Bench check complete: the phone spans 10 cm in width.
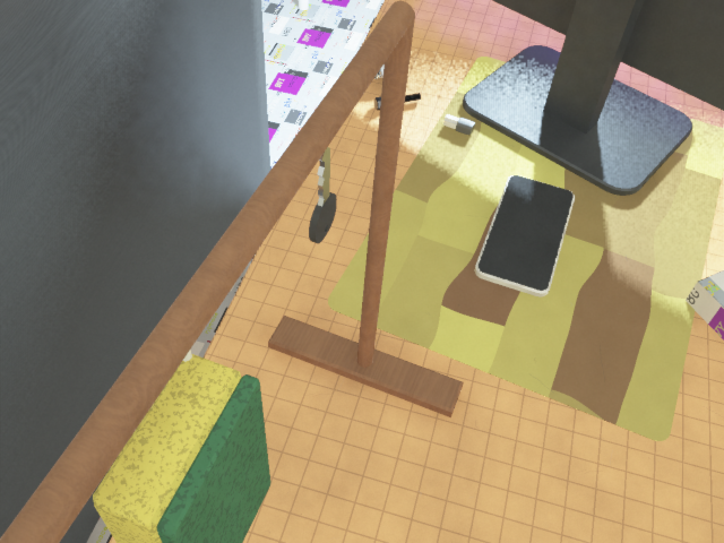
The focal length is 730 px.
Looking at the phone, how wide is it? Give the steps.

Real size: about 10.0 cm (your figure)
There's nothing to calculate: the width is 10.0 cm.
